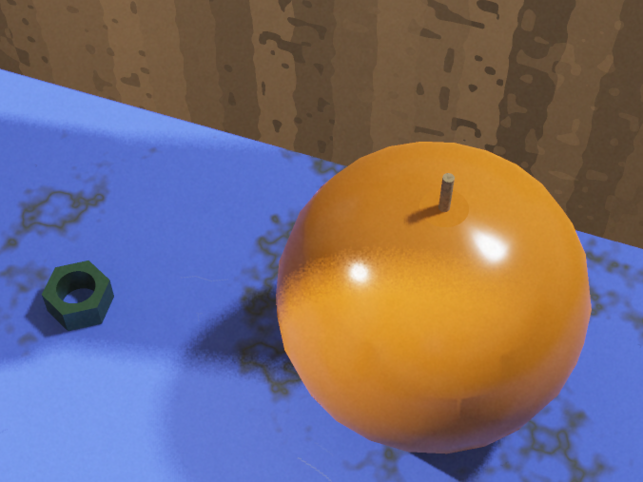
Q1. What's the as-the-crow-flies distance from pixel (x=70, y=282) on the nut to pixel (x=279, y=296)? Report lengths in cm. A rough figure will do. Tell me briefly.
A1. My estimate is 8 centimeters.

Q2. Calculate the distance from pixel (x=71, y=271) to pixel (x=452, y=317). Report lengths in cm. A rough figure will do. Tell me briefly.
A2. 12 centimeters or so.

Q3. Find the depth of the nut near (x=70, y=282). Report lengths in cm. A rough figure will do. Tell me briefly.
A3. The camera is 31 centimeters from the nut near (x=70, y=282).

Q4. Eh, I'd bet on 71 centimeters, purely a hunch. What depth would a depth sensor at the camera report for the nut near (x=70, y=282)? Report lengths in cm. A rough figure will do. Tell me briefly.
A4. Its depth is about 31 centimeters.

